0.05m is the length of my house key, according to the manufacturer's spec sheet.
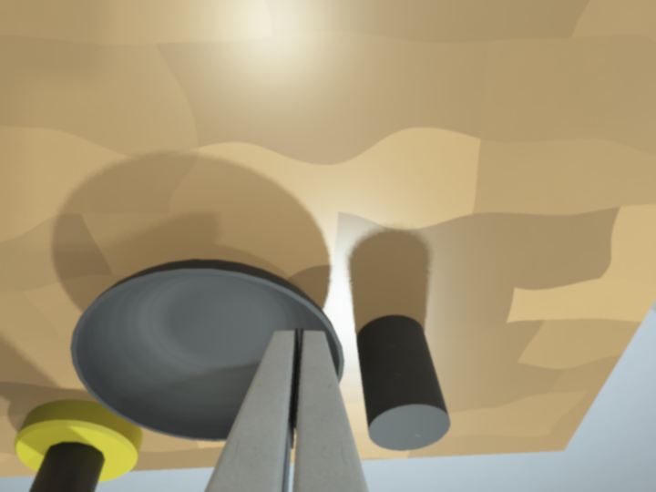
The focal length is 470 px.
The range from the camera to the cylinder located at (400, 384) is 0.27m.
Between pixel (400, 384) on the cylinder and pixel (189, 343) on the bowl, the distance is 0.14m.
